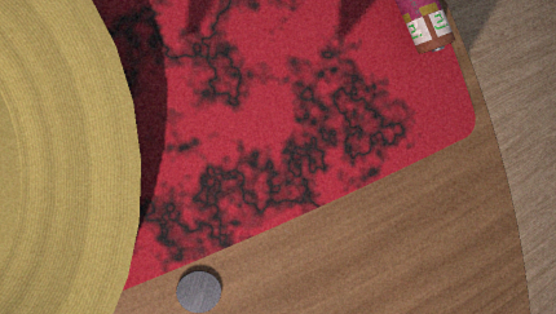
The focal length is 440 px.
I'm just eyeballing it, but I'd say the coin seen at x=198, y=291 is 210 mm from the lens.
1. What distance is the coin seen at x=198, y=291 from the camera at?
171 mm
